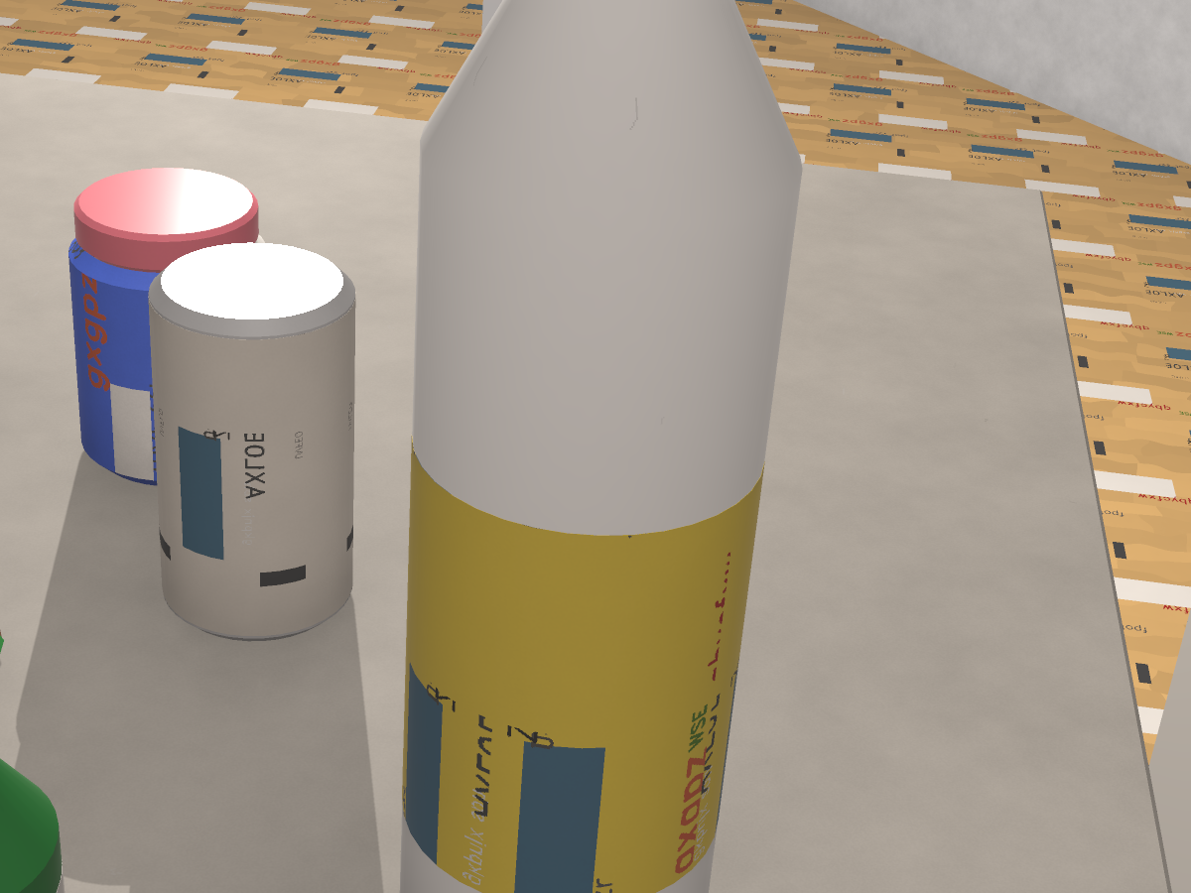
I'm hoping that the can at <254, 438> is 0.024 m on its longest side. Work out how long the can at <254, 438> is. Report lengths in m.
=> Around 0.133 m
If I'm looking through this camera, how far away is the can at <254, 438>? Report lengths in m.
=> Around 0.626 m
